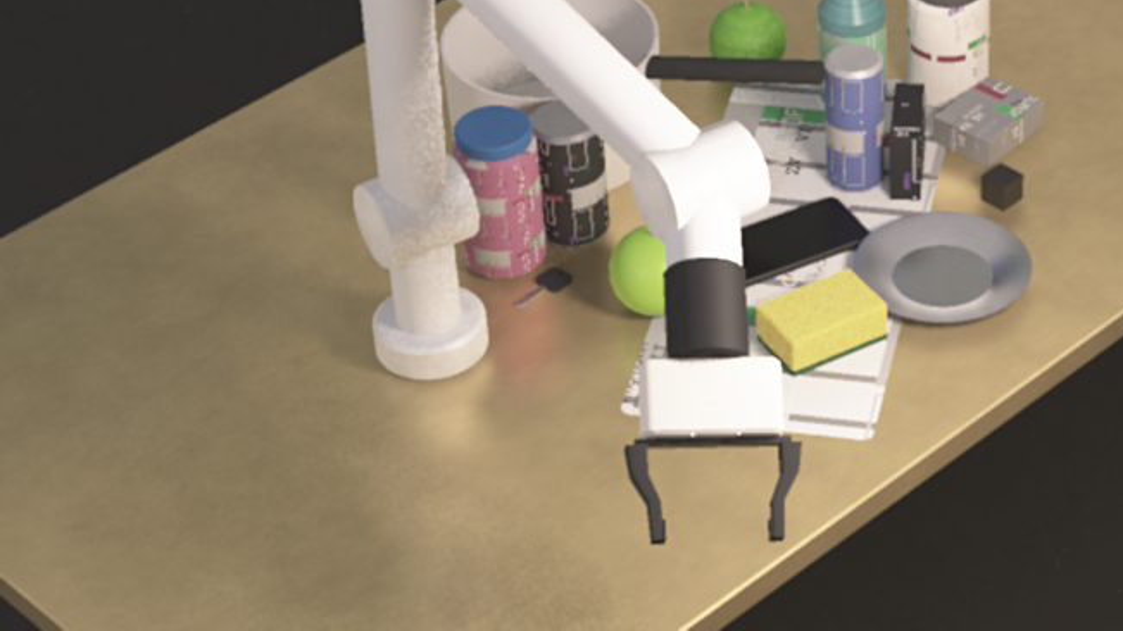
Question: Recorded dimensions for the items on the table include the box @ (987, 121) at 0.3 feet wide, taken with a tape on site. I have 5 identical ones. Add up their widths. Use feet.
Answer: 1.5 feet

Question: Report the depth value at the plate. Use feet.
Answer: About 9.3 feet

